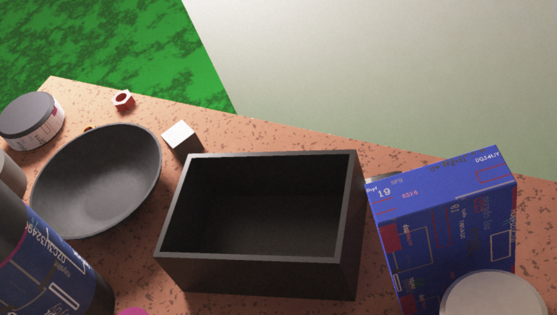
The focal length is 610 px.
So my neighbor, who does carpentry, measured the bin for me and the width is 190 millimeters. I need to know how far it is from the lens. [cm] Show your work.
Physical size = 19.0 cm (from the question)
Opposite edges: (166, 214), (364, 225)
Size in pixels = √((364 - 166)² + (225 - 214)²) = 198 px
Depth = focal length × physical size / size in pixels = 610 × 19.0 / 198 = 58.5 cm
